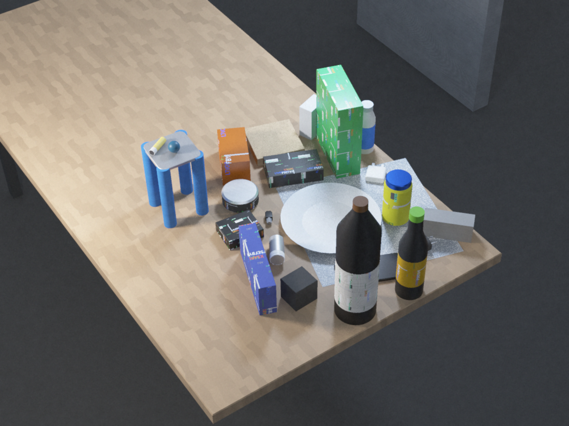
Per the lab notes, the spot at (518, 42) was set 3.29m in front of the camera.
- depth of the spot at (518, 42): 3.29m
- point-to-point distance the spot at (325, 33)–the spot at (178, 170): 1.66m
